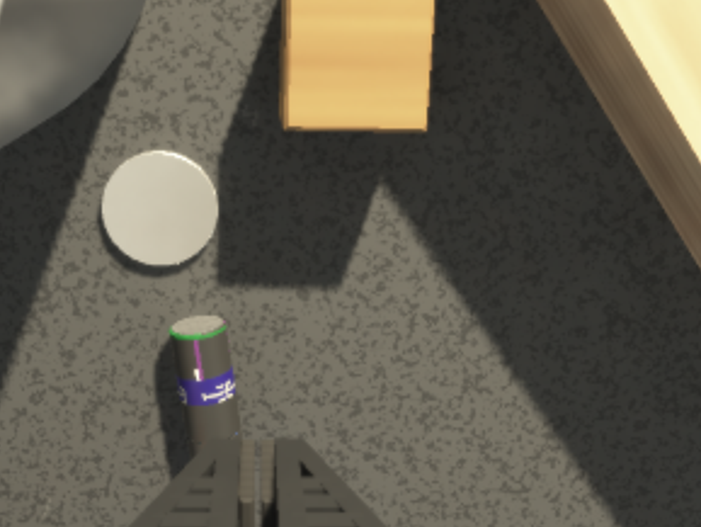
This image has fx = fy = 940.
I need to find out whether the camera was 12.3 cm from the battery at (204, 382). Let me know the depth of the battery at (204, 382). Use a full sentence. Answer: The z-distance from the camera to the battery at (204, 382) is 16.8 cm.
